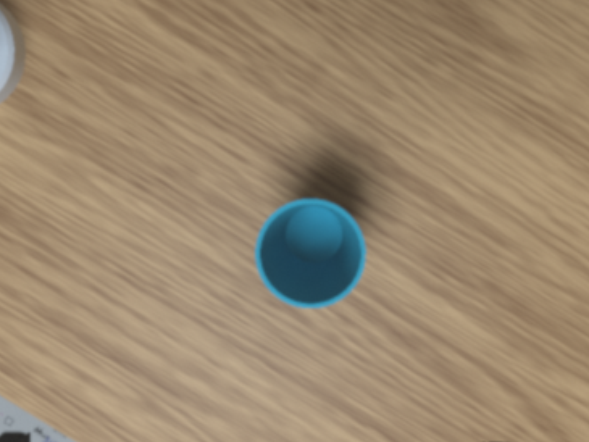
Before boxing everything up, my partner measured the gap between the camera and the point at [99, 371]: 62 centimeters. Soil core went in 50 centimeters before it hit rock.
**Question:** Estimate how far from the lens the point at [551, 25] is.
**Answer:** 55.4 centimeters

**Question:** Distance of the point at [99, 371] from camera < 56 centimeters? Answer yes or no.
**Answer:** No

